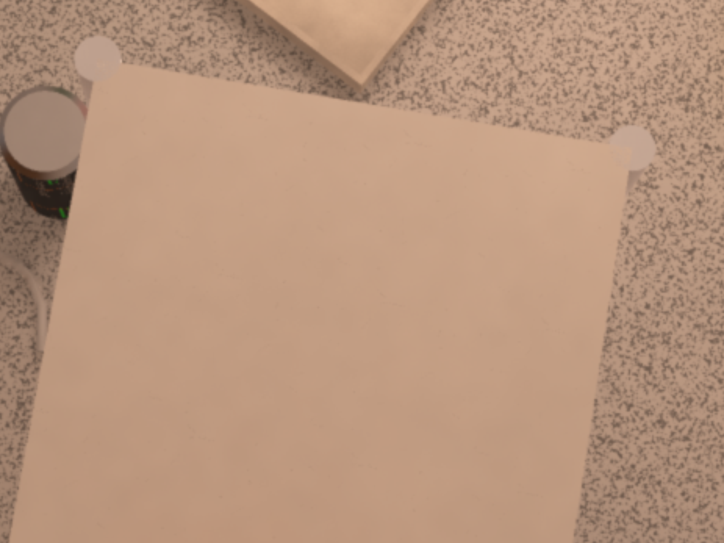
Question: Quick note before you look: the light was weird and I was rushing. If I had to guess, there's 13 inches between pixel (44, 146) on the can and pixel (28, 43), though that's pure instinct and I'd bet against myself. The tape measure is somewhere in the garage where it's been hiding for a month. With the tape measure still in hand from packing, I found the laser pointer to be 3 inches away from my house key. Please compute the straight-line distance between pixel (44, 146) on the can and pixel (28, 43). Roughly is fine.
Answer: 6 inches.

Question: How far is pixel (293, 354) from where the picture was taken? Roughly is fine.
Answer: 42 inches.

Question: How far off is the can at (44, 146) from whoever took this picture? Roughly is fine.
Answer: 58 inches.

